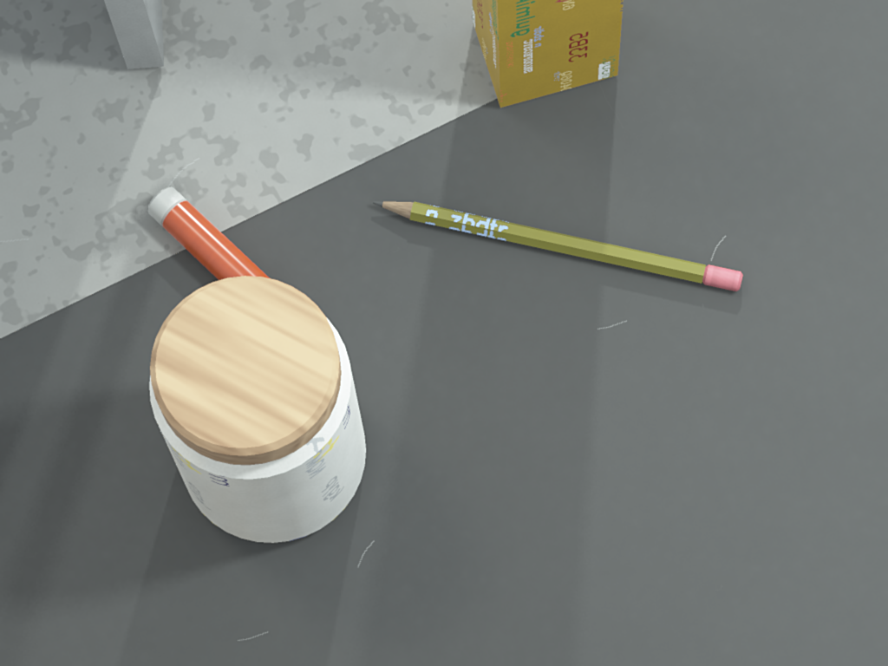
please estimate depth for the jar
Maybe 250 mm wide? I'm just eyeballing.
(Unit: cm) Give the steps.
Real size ≈ 6.5 cm
Opposite edges: (163, 435), (353, 383)
Size in pixels = √((353 − 163)² + (435 − 383)²) = 197 px
Focal length ≈ 2620 px
Distance from the camera = focal length × real size / size in pixels = 2620 × 6.5 / 197 = 86.4 cm
